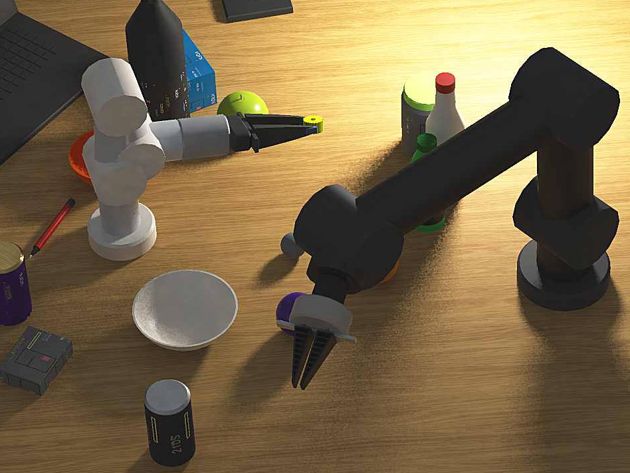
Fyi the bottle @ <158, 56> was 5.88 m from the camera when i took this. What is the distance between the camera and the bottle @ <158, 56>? 5.88 m.
